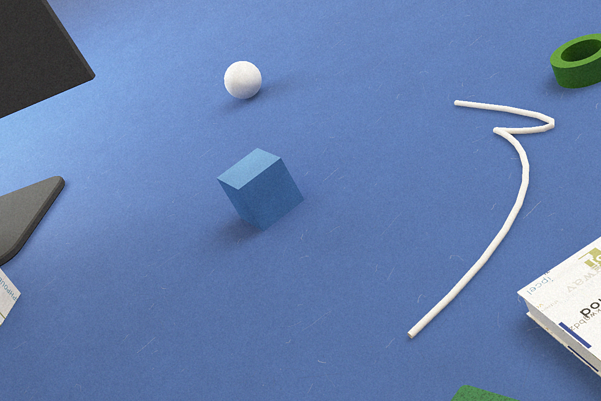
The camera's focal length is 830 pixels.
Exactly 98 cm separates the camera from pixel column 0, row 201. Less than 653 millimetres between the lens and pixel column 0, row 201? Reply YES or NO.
NO

